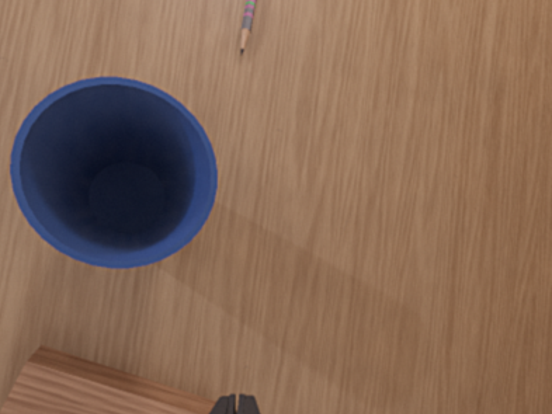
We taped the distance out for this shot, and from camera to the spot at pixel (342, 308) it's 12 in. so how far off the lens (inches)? 12 in
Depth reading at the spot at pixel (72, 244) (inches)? 5.7 in
